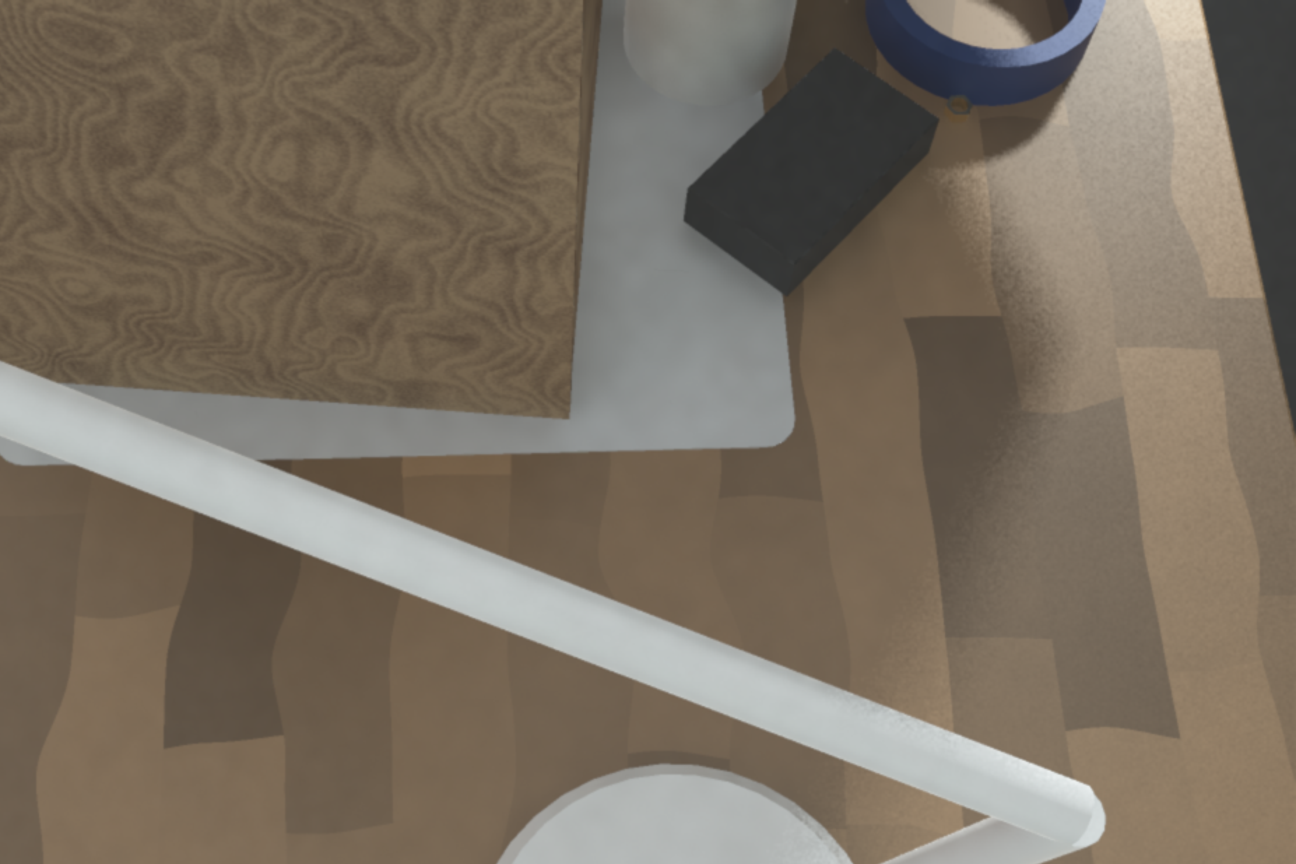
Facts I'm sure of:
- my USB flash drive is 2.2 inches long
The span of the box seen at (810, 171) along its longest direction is 3.7 inches.
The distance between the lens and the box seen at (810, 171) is 26.3 inches.
